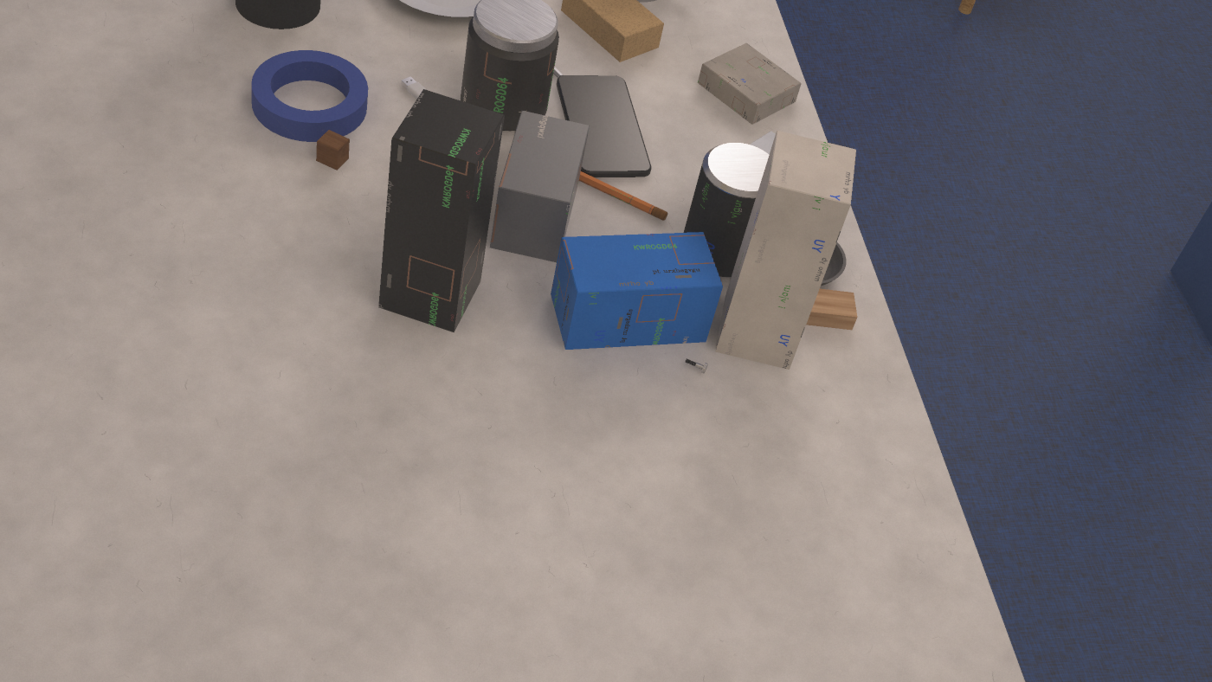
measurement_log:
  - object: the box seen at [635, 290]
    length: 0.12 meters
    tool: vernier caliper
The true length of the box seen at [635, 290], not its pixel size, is 0.12 meters.
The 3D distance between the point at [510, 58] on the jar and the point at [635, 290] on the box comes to 0.23 meters.
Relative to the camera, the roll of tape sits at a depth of 1.22 meters.
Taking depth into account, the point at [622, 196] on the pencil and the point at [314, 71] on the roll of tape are 0.26 meters apart.
